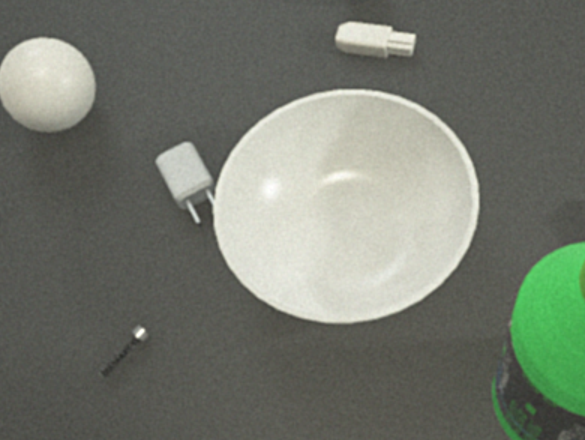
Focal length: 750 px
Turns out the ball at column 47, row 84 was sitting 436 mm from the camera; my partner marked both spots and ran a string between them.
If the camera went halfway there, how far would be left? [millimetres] 218 mm.
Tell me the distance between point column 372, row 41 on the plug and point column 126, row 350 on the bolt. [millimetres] Around 234 mm.
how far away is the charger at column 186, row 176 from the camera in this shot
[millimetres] Around 430 mm.
